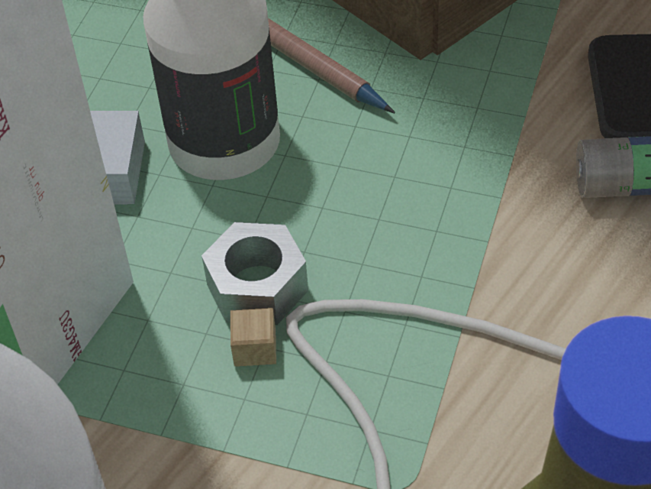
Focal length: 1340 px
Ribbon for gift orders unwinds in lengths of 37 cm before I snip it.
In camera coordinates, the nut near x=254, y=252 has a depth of 58 cm.
